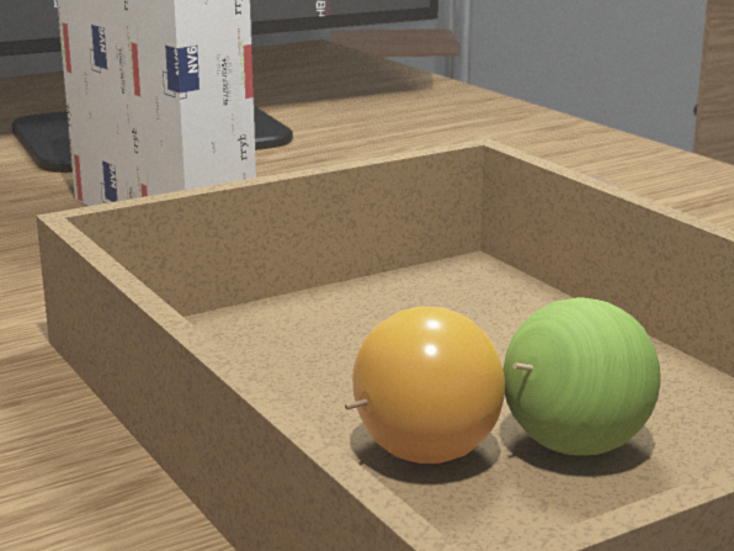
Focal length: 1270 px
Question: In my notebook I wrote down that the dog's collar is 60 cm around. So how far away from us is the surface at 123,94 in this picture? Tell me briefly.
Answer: Approximately 85.9 cm.

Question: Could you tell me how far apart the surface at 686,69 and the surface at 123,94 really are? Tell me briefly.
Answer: Straight line: 312.9 cm.

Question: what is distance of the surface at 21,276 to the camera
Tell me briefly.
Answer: Roughly 80.8 cm from the viewpoint.

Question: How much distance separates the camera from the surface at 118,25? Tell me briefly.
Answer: Somewhere near 84.2 cm.

